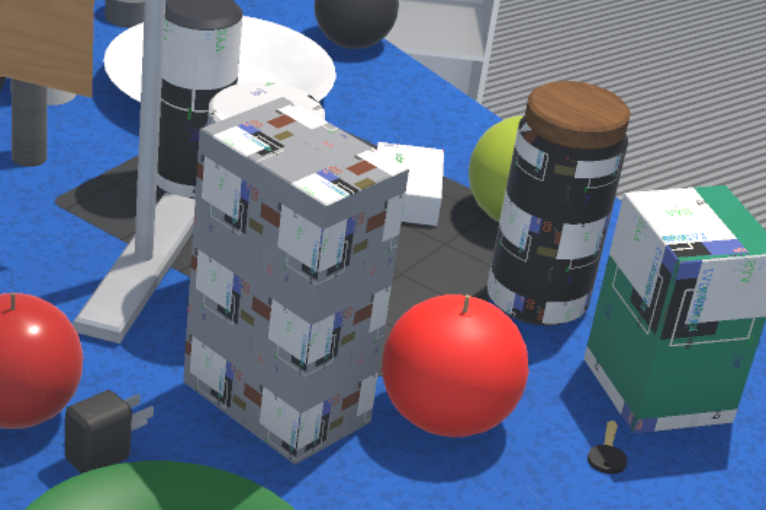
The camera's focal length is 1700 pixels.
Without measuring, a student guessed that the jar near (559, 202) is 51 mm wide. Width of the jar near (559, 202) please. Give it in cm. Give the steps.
Depth ~ 101.9 cm
Edge pixels: (506, 193), (610, 213)
Size in the image = sqrt((610 - 506)**2 + (213 - 193)**2) = 106 px
True size = depth * size in the image / focal length = 101.9 * 106 / 1700 = 6.4 cm
